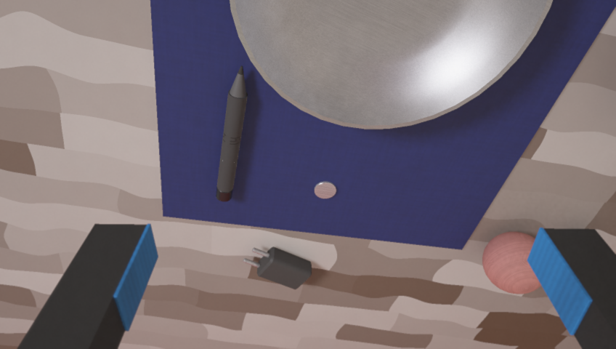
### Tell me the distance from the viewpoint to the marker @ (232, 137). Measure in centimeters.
roughly 33 cm

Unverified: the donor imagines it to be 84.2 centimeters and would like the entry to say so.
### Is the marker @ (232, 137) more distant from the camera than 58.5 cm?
nope

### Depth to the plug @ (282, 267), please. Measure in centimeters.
roughly 42.7 cm

